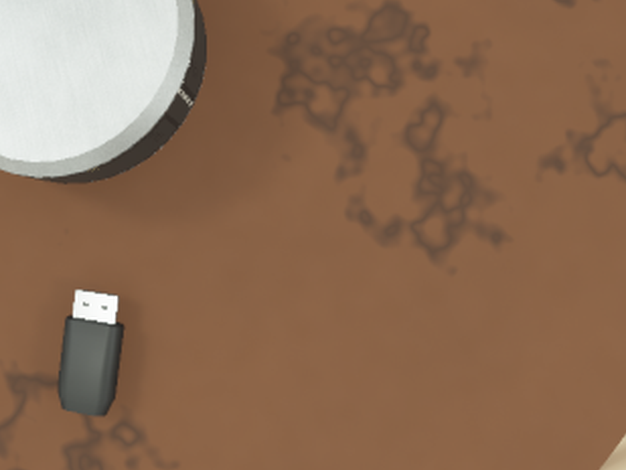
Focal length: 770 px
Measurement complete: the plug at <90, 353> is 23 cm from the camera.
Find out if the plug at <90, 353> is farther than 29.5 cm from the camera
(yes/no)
no

